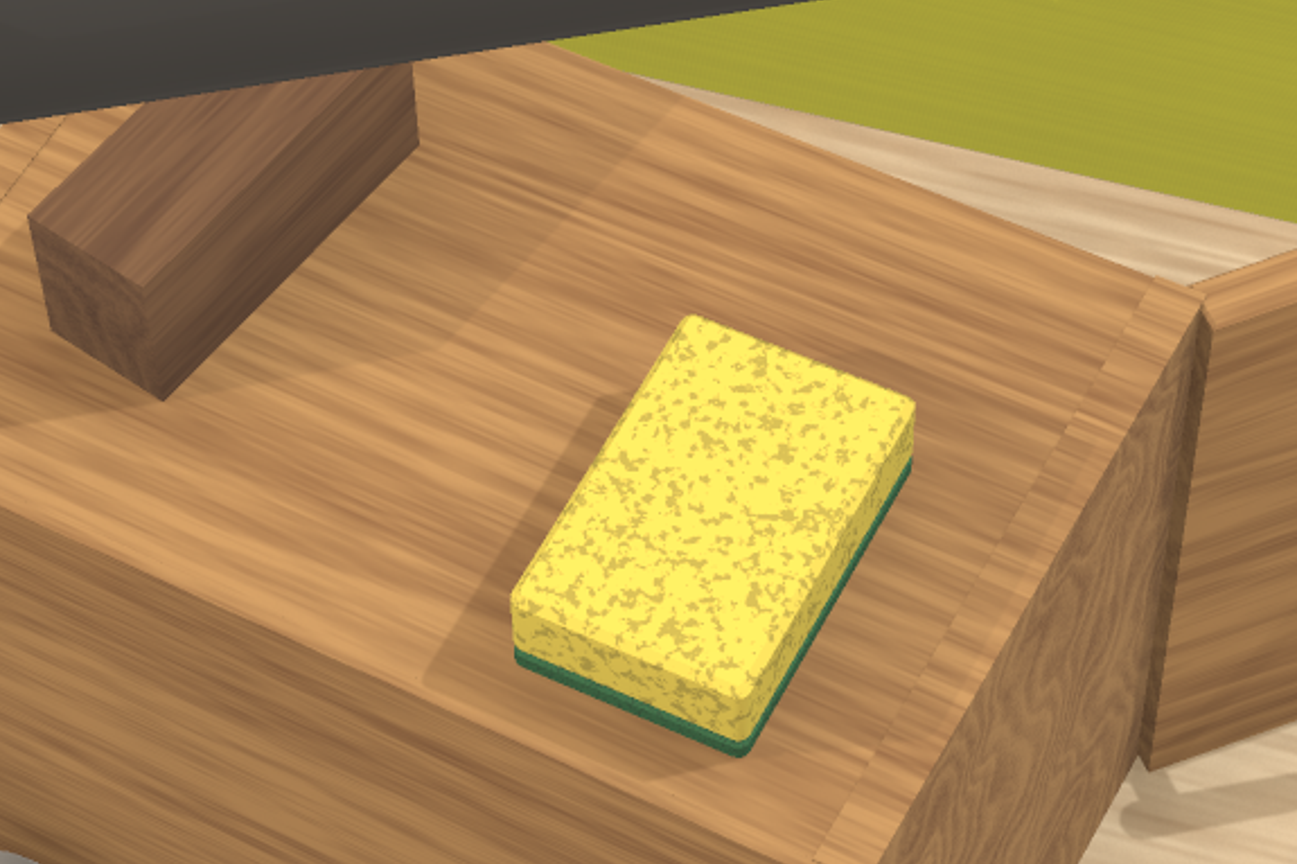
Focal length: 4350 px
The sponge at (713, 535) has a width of 6 cm.
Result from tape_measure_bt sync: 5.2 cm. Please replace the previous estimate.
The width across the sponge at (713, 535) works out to 5.2 cm.
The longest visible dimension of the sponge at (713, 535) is 7.8 cm.
